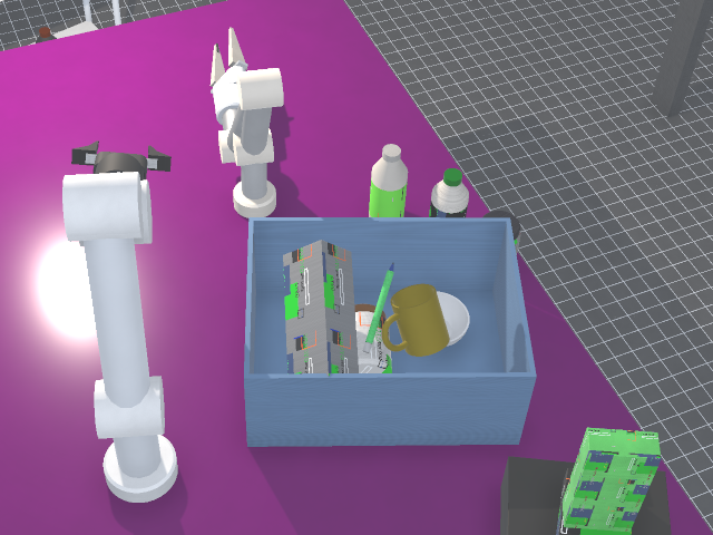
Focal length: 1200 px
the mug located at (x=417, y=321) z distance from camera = 1.75 meters
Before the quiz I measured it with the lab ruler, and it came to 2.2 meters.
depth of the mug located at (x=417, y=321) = 2.2 meters
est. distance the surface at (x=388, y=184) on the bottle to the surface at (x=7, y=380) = 0.84 meters
